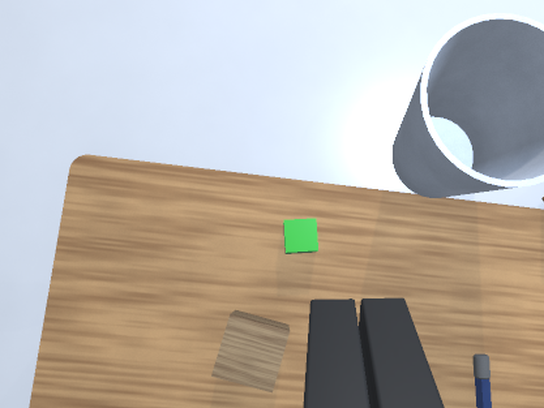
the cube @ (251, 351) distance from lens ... 10 in
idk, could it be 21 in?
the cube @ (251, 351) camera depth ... 10 in
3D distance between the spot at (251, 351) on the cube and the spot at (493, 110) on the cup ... 8 in
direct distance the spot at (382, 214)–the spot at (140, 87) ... 7 in
